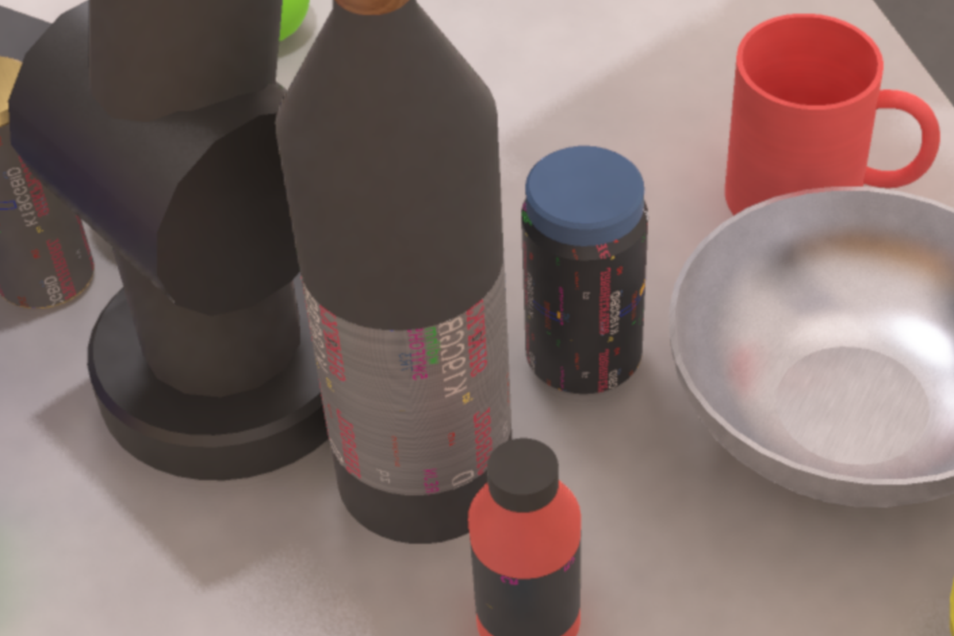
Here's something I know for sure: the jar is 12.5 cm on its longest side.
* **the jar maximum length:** 12.5 cm
